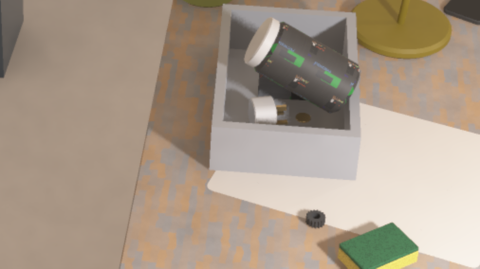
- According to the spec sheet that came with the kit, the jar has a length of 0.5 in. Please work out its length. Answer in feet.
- It looks closer to 0.5 ft, so I'd double-check that 0.5 in.
